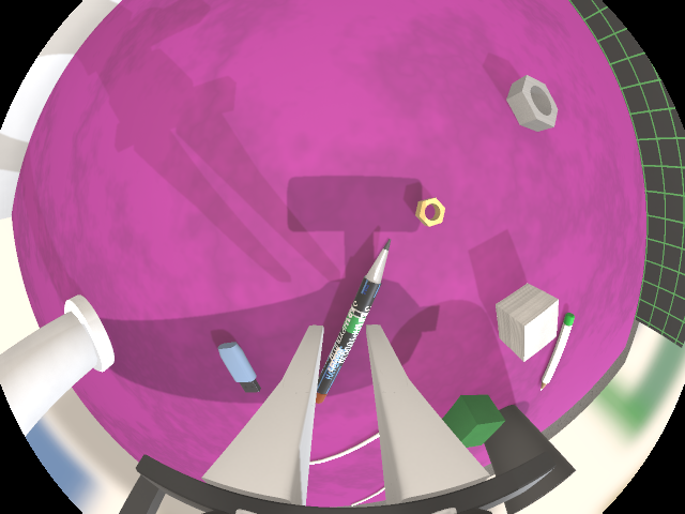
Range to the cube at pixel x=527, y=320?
9.5 centimeters

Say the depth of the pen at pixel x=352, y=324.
11.4 centimeters

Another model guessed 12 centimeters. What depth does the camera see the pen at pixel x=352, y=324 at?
11.4 centimeters

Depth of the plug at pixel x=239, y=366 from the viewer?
12.3 centimeters

